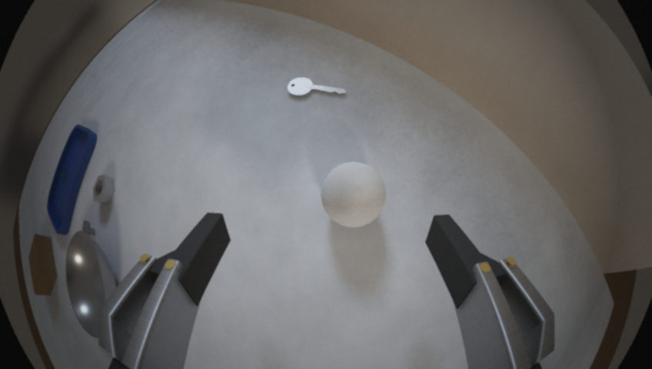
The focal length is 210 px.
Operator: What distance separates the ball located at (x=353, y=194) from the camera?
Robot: 11.9 cm
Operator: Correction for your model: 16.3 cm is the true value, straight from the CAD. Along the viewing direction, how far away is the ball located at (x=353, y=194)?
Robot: 16.3 cm
